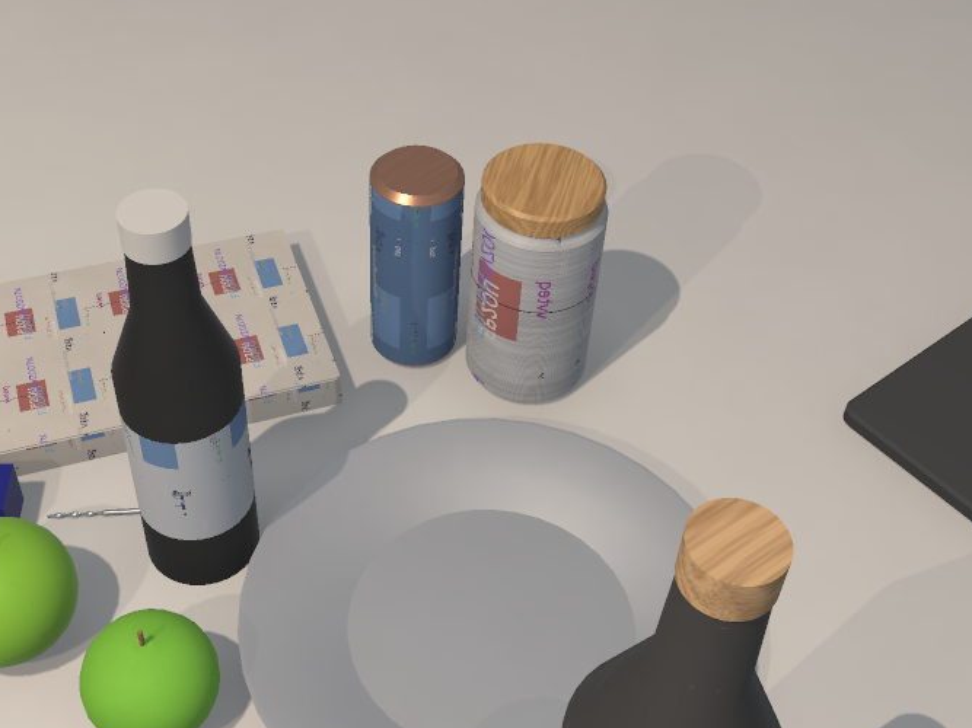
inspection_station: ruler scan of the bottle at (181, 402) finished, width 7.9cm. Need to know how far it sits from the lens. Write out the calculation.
True size = 7.9 cm (your figure)
Edges: (115, 394), (242, 378)
Apparent size = sqrt((242 - 115)**2 + (394 - 378)**2) = 128 px
Focal length ~ 1360 px
Depth = focal length * true size / apparent size = 1360 * 7.9 / 128 = 83.9 cm
